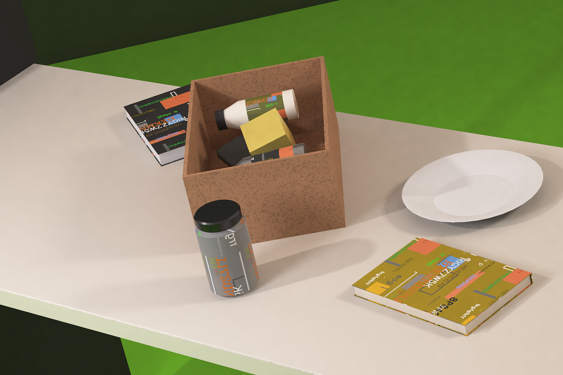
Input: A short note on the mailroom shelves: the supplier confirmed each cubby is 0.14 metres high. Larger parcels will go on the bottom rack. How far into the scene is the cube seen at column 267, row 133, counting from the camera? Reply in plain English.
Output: It's about 2.56 metres away.
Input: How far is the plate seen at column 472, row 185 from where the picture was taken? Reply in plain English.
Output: I'd estimate 2.53 metres.
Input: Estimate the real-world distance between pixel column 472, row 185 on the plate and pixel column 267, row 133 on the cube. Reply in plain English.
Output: Around 0.29 metres.
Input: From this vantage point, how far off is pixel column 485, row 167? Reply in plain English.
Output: 2.56 metres, roughly.
